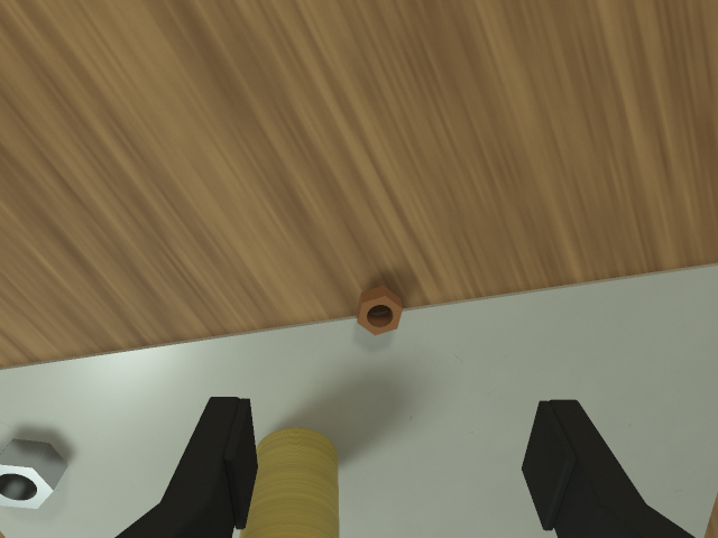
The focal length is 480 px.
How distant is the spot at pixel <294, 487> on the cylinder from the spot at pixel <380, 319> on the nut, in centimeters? Close to 9.1 cm.
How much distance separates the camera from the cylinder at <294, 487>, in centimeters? Somewhere near 23.3 cm.
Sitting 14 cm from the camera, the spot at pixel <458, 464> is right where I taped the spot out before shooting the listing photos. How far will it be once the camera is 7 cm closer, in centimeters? That would be 7 cm.
